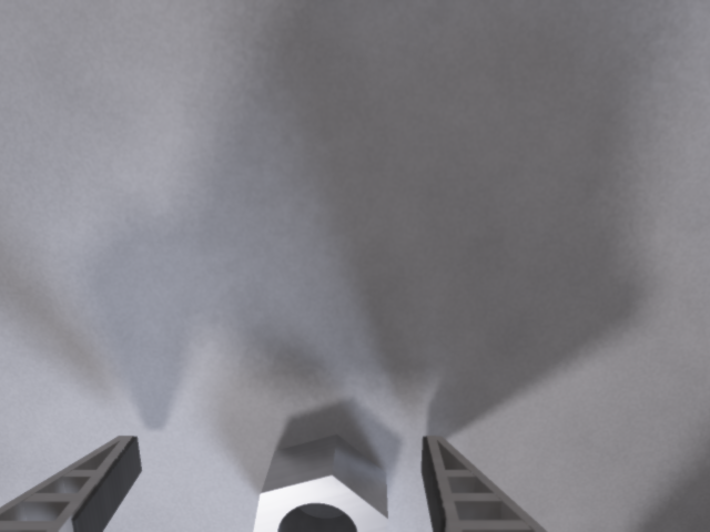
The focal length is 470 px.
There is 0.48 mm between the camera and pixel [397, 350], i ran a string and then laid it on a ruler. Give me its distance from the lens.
That 0.48 mm doesn't fit this picture. I'd estimate 98 mm.

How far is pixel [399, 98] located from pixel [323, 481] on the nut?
approximately 74 mm

